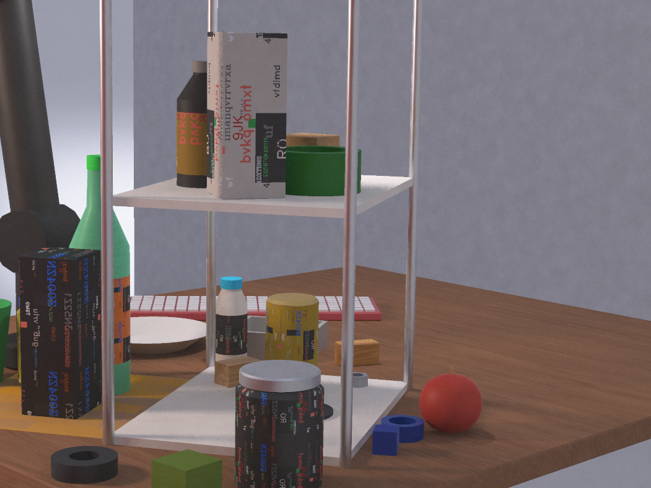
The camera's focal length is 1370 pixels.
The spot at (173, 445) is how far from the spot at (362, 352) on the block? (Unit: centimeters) 46 centimetres
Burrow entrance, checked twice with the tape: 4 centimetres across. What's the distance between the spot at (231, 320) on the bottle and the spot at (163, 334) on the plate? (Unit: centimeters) 21 centimetres
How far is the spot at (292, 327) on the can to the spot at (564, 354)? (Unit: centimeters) 51 centimetres
